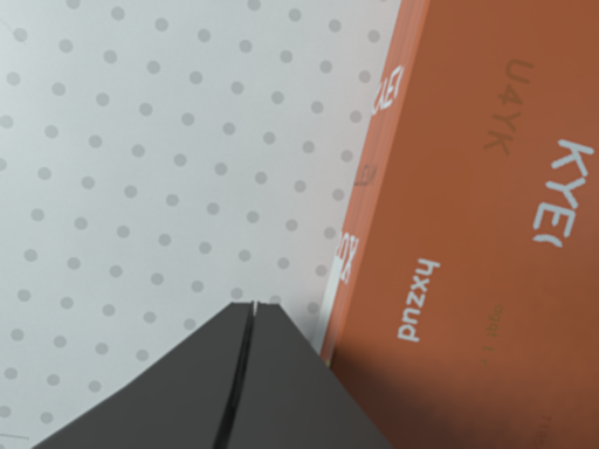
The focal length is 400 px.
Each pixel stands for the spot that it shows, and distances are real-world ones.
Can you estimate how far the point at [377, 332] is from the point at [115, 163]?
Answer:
8.3 centimeters.
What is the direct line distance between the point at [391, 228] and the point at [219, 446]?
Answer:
5.7 centimeters.
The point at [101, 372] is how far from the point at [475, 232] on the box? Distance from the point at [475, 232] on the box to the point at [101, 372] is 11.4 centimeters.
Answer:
11.4 centimeters.
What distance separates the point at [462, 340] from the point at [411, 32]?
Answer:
7.8 centimeters.
